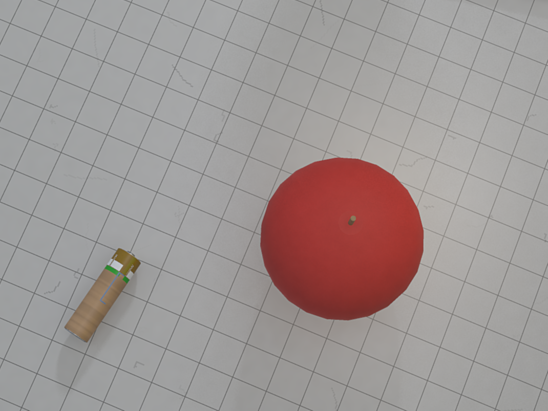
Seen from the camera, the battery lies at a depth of 25 inches.
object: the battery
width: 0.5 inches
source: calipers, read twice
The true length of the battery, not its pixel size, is 1.8 inches.
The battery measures 0.5 inches across.
